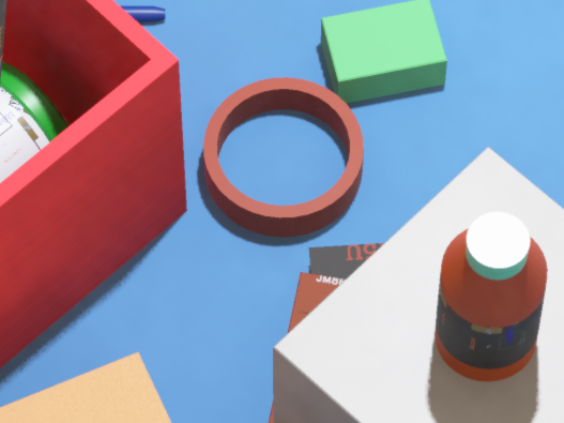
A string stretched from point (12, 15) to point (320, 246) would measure 22 centimeters.
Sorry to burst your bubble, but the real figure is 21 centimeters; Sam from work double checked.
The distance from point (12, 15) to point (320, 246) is 21 centimeters.
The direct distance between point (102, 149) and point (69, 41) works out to 10 centimeters.
